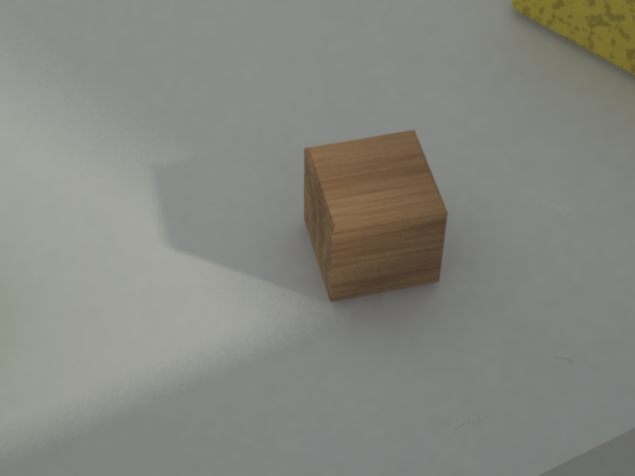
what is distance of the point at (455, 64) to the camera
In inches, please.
About 15.8 inches.
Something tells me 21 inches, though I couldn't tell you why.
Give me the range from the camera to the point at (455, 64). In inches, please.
About 15.8 inches.
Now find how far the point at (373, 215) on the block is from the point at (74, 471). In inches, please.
About 3.5 inches.
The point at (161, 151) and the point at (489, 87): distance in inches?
About 3.7 inches.
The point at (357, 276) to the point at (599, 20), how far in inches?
About 4.4 inches.
